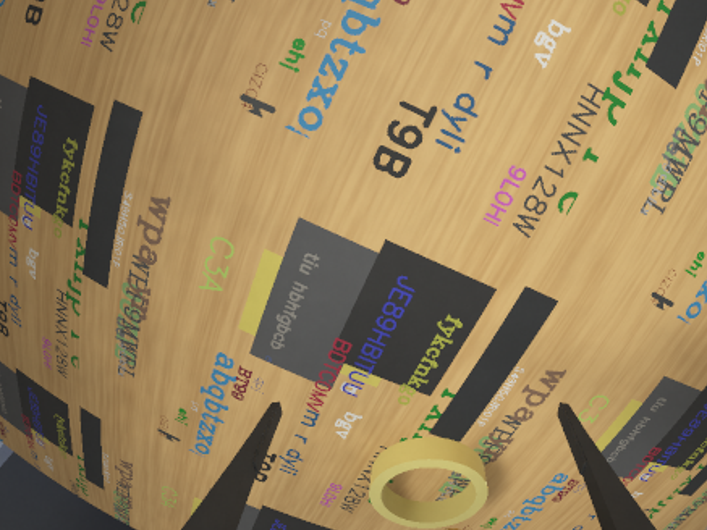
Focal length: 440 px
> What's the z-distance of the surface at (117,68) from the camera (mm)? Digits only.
246
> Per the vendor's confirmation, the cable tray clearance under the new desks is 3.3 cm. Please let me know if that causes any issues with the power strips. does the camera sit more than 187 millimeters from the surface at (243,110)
Yes.
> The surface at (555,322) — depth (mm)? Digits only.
271
